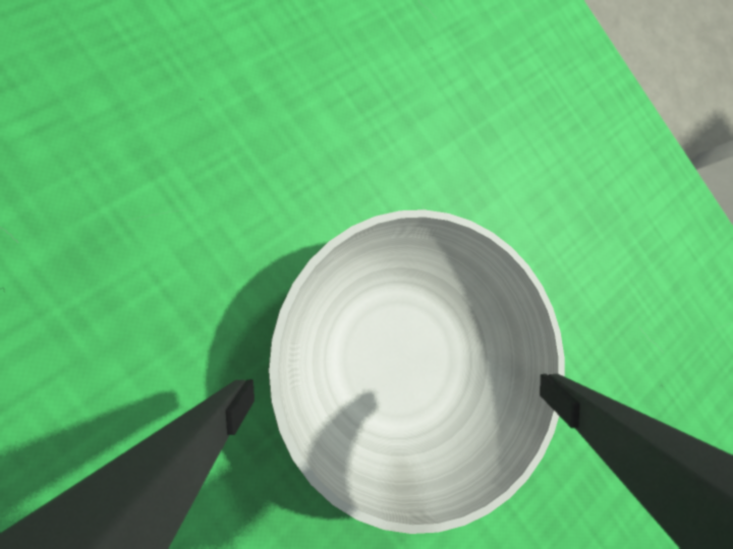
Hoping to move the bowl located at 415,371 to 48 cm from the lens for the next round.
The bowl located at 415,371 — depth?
Approx. 20.3 cm
